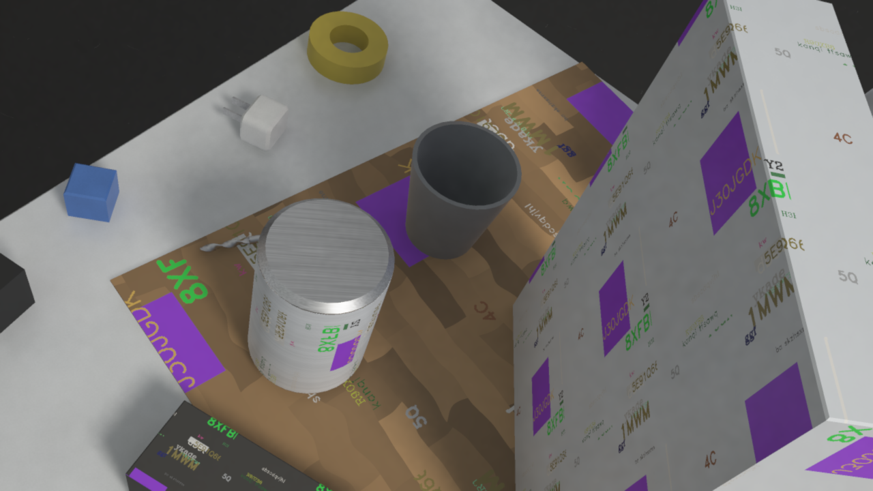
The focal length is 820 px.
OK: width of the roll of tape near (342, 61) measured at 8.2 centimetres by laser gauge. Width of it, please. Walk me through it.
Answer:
True size ≈ 8.2 cm (given)
No estimate is needed, so the answer is 8.2 cm.
